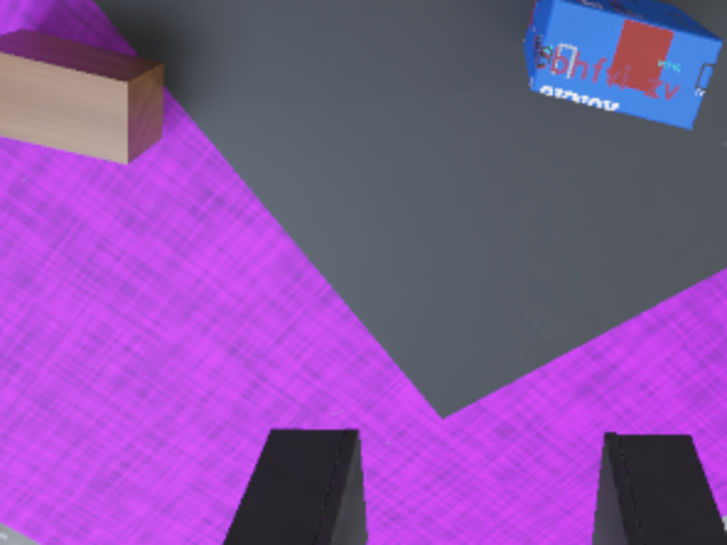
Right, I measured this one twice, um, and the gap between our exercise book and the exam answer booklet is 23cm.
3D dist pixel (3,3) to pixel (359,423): 27cm
